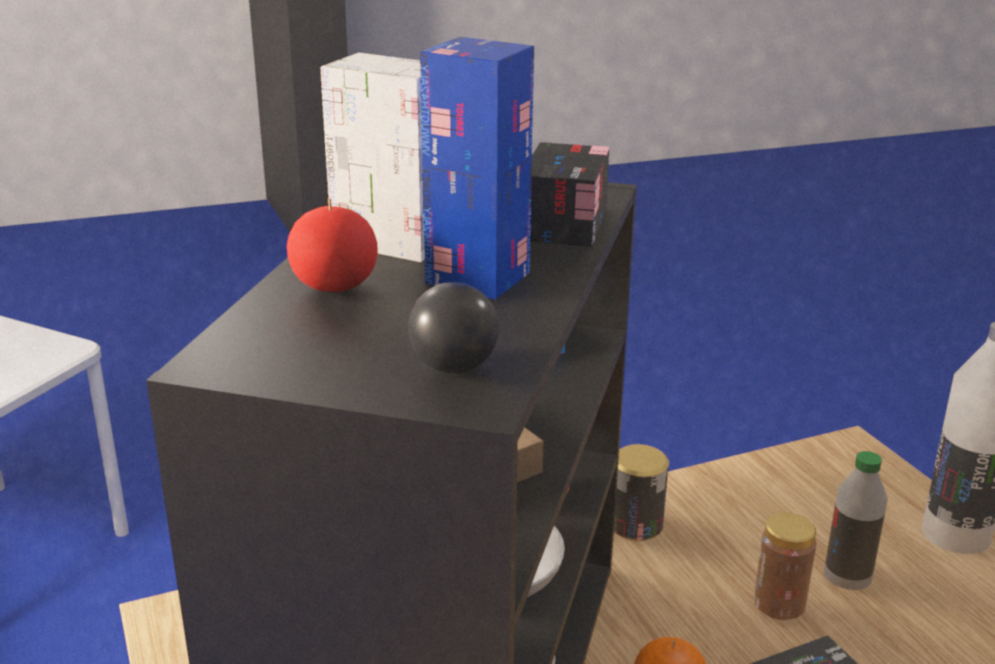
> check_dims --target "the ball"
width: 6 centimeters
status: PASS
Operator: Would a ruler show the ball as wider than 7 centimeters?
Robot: no
